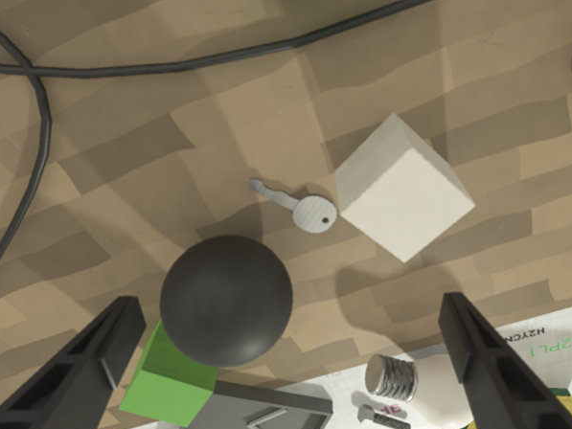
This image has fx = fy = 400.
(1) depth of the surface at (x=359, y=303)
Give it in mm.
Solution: 256 millimeters
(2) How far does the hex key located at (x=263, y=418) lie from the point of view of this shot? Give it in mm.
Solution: 320 millimeters
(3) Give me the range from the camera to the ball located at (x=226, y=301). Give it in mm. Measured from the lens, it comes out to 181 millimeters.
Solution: 181 millimeters
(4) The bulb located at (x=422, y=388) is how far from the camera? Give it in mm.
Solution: 250 millimeters
